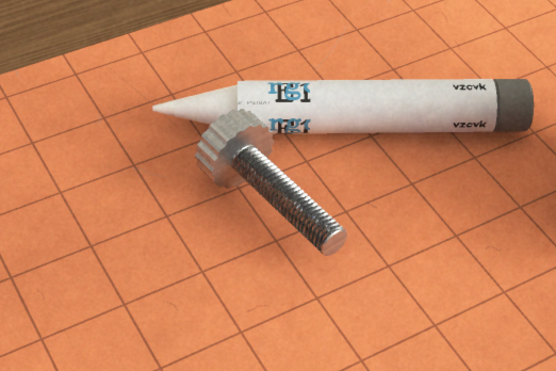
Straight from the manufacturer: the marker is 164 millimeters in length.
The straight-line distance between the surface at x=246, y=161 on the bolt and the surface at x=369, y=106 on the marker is 62 millimeters.
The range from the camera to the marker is 495 millimeters.
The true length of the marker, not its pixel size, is 164 millimeters.
